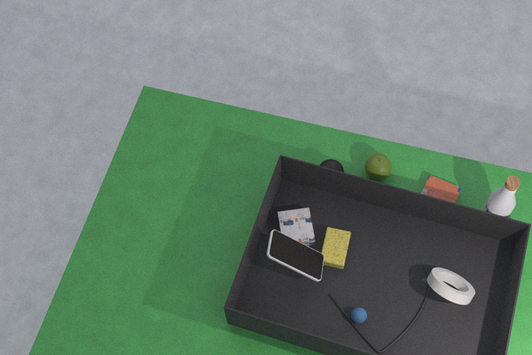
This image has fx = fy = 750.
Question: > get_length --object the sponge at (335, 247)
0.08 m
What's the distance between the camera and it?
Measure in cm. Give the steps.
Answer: True size = 8.0 cm (your figure)
Opposite edges: (330, 267), (338, 229)
Size in pixels = √((338 - 330)² + (267 - 229)²) = 39 px
Distance from the camera = focal length · true size / size in pixels = 750 · 8.0 / 39 = 153.8 cm
